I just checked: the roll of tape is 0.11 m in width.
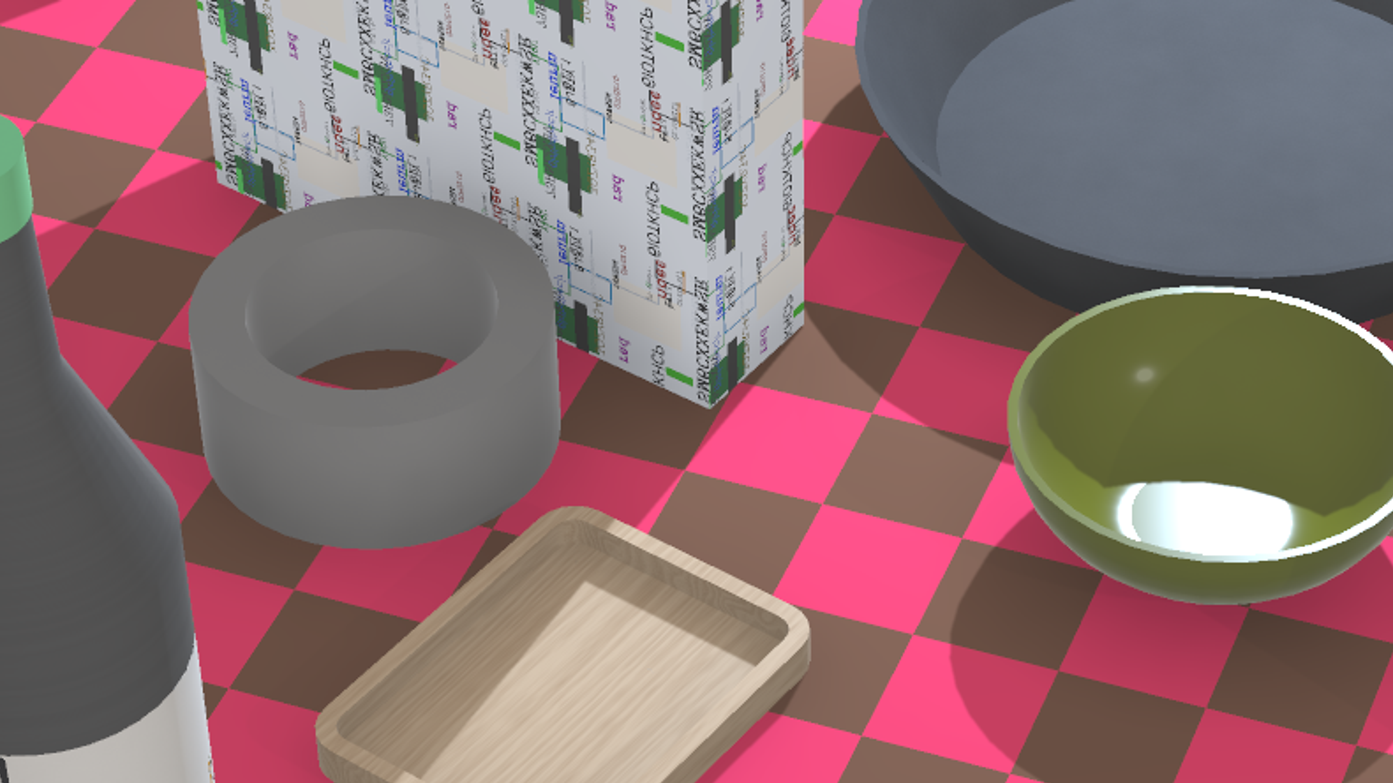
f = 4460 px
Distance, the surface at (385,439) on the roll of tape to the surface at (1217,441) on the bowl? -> 0.26 m
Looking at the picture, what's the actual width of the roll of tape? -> 0.11 m
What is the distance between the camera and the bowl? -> 1.4 m
